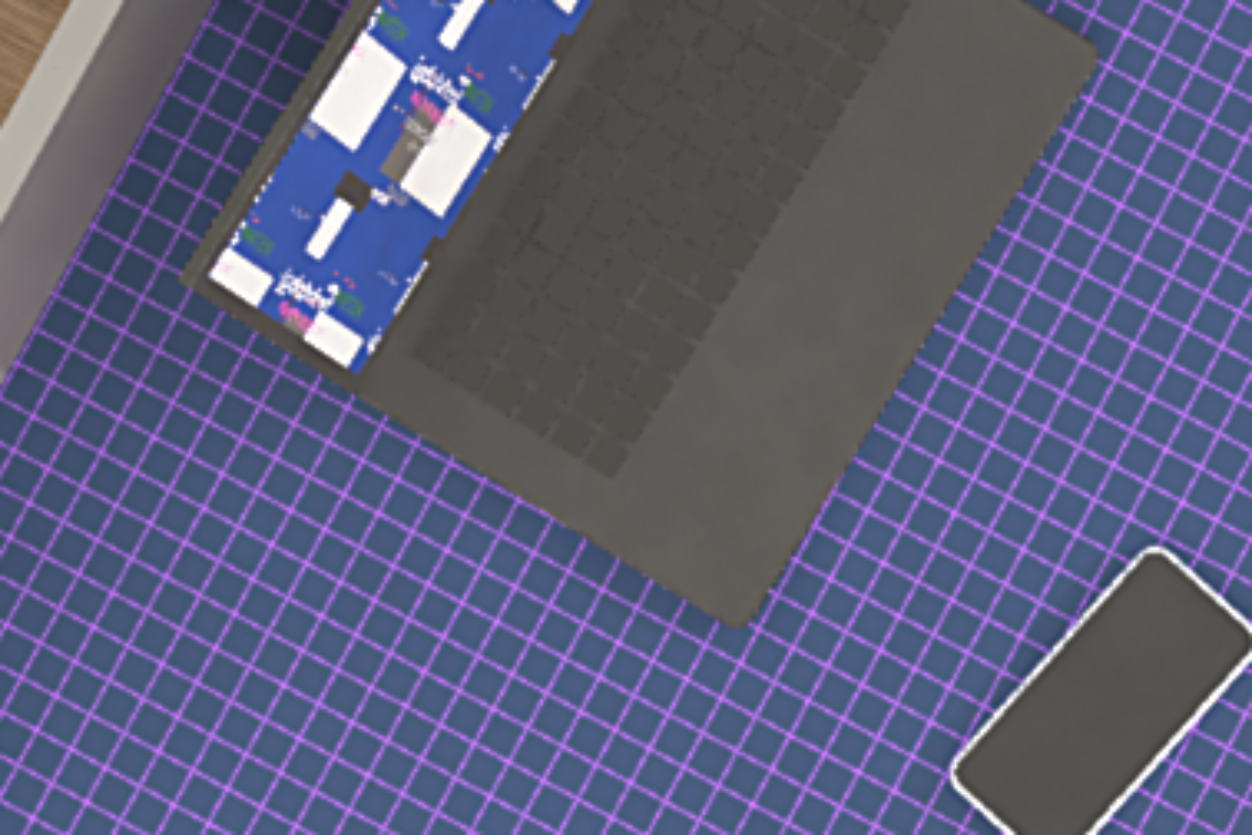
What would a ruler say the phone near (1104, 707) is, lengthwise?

14 cm

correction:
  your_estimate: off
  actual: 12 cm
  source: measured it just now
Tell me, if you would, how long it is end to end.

12 cm

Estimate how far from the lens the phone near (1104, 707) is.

229 cm

